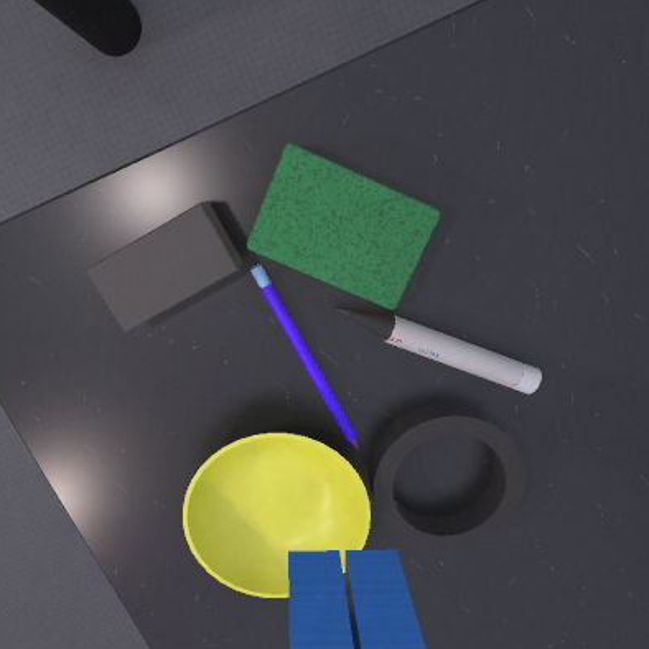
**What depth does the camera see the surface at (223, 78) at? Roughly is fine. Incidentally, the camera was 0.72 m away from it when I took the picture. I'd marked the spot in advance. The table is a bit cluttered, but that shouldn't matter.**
0.72 m

